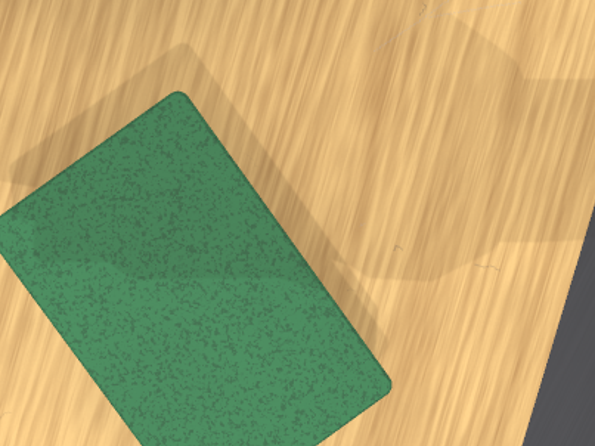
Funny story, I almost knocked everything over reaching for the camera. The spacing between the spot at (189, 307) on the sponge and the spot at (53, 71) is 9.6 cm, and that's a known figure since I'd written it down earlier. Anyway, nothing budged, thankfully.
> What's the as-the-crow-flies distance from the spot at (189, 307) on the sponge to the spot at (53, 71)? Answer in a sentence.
As the crow flies, the spot at (189, 307) on the sponge to the spot at (53, 71) is 9.6 cm.
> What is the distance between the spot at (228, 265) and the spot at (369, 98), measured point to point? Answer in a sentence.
Measured point to point, the spot at (228, 265) and the spot at (369, 98) are 8 cm apart.
